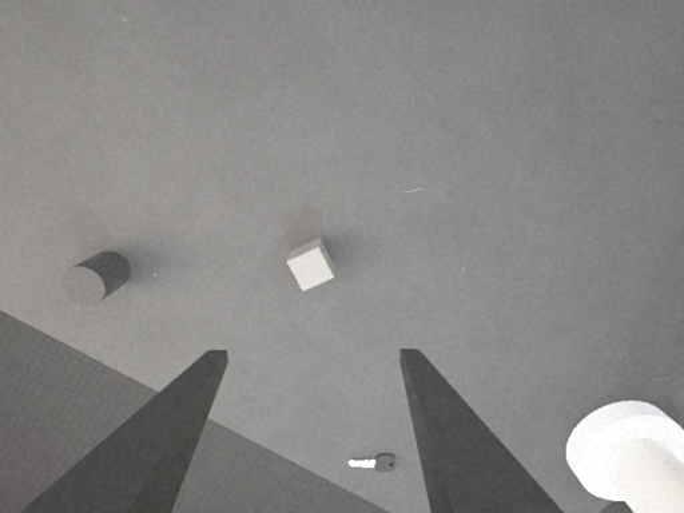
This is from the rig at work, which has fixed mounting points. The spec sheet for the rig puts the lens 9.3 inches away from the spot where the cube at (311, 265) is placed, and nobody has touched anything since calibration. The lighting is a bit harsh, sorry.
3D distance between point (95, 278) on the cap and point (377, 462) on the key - 10.3 inches
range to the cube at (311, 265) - 9.3 inches
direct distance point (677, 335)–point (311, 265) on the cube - 11.5 inches
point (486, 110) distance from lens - 9.1 inches
